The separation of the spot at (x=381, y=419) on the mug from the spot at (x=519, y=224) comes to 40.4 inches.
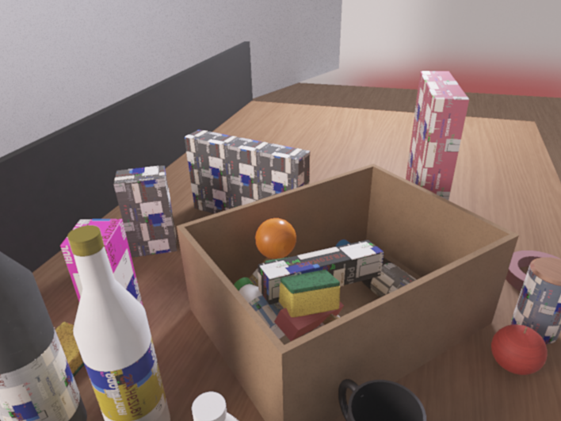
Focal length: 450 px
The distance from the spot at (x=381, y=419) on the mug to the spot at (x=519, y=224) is 40.4 inches.
